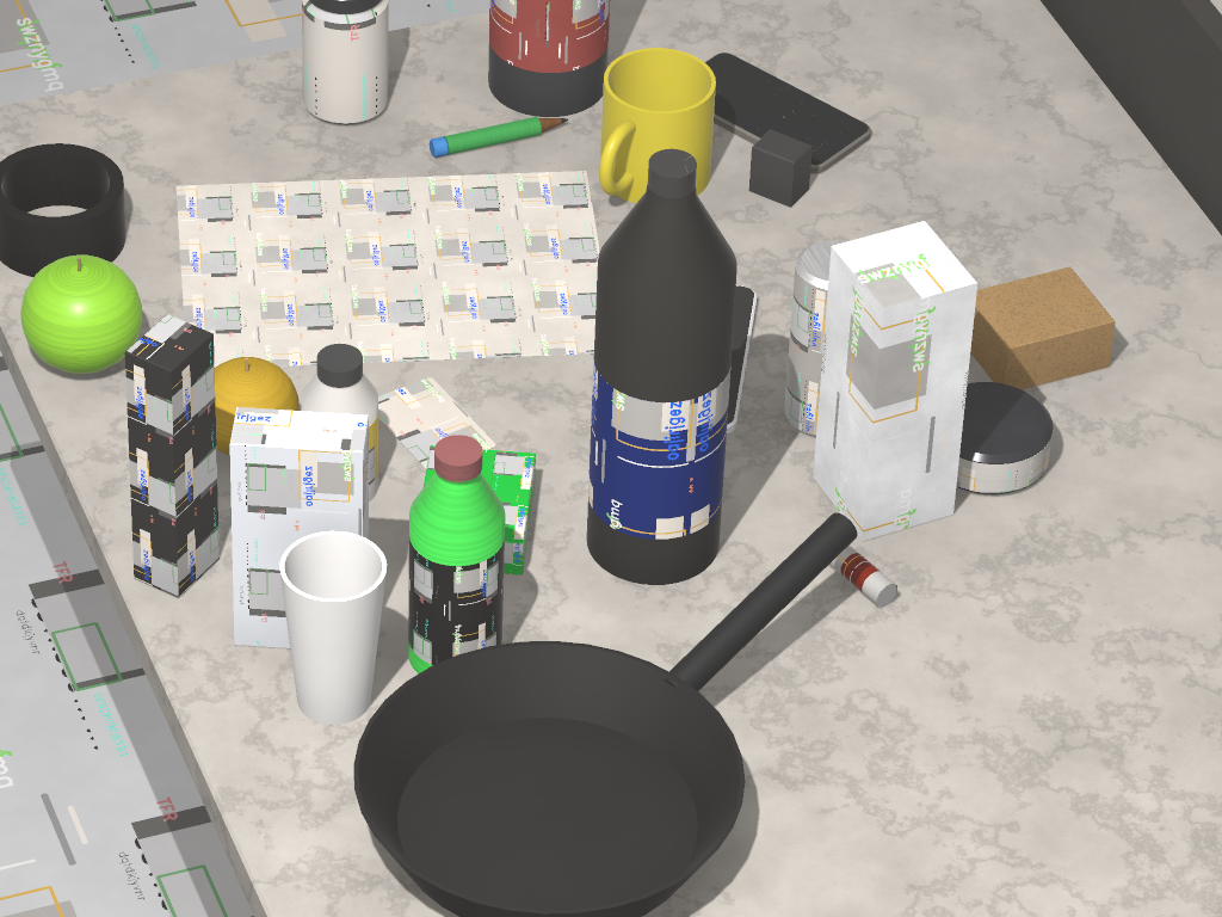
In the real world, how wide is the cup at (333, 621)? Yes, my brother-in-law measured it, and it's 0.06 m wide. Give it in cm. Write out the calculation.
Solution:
Actual span = 6.0 cm (as stated)
So the width is 6.0 cm.
